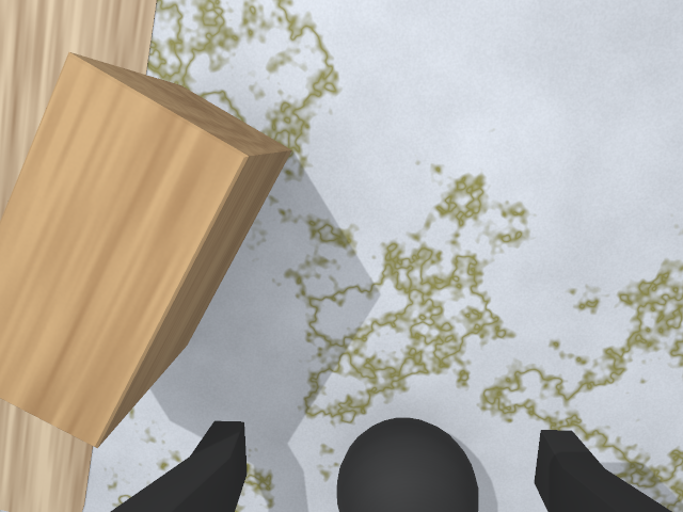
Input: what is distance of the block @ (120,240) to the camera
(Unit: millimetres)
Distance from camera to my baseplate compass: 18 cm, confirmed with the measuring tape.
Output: 98 millimetres
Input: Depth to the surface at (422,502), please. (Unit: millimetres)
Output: 131 millimetres
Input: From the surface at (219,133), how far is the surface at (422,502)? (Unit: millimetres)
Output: 106 millimetres
